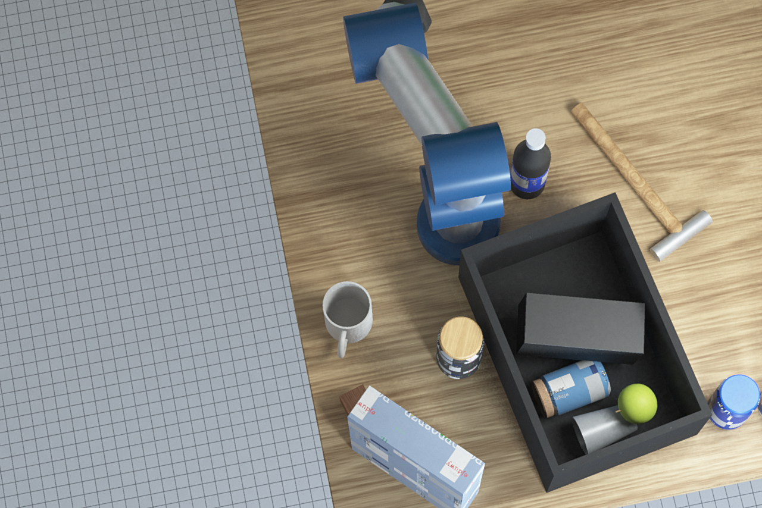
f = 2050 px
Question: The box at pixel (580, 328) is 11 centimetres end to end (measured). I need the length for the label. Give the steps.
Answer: Actual span = 11.0 cm (as stated)
So the length is 11.0 cm.
